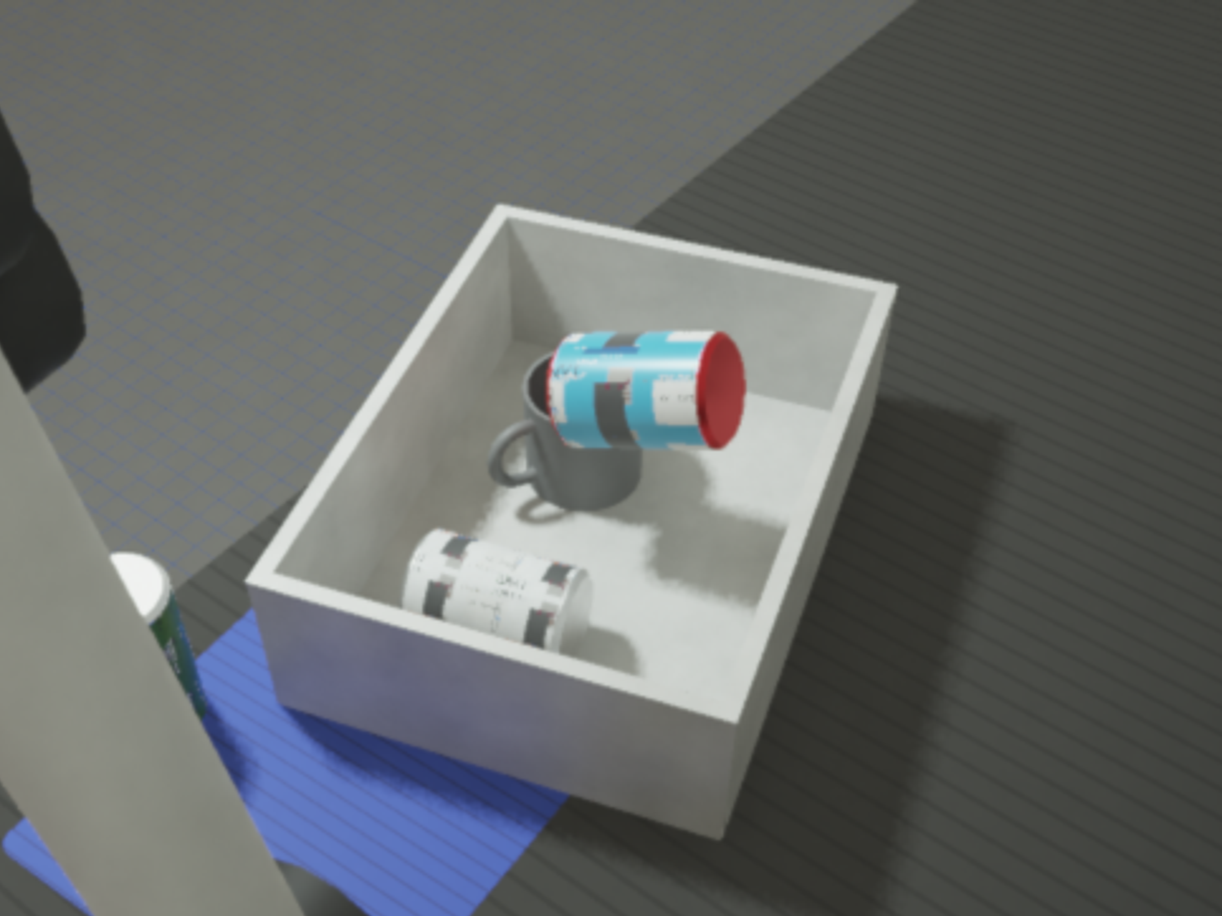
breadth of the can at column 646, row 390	72 millimetres
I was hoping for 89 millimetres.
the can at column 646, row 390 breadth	72 millimetres
